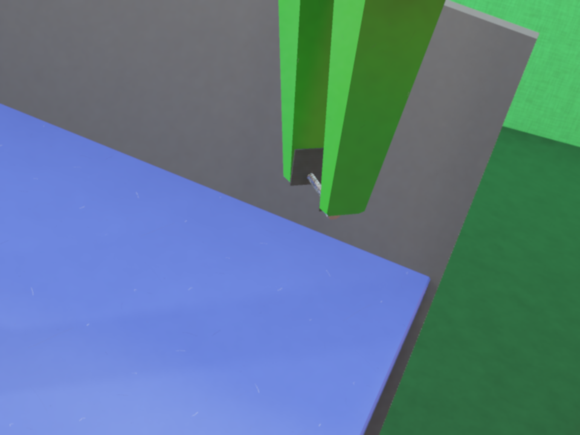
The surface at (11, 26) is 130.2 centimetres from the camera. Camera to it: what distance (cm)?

130.2 centimetres

